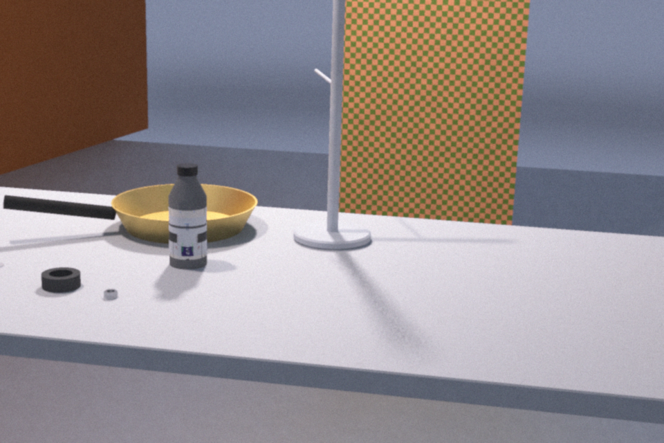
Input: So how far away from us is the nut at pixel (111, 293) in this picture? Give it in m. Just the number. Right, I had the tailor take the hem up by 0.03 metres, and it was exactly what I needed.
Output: 1.34
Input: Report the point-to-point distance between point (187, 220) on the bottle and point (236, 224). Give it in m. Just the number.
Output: 0.18
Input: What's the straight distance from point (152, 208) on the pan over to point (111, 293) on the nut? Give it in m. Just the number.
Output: 0.42
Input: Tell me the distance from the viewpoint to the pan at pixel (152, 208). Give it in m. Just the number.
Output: 1.74
